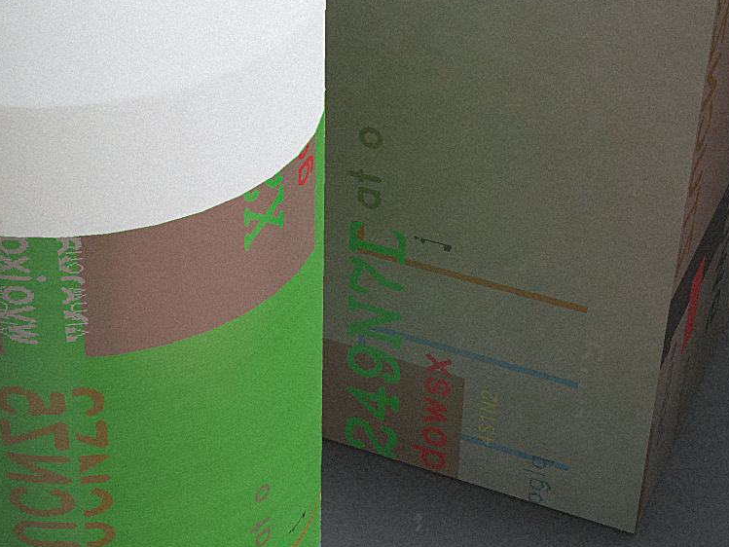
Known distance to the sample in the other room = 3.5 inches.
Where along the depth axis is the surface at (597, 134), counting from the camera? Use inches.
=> about 9.6 inches
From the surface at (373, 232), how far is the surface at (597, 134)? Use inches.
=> about 1.7 inches
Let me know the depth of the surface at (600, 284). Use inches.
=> about 10.2 inches
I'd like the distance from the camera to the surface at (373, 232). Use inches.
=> about 10.7 inches
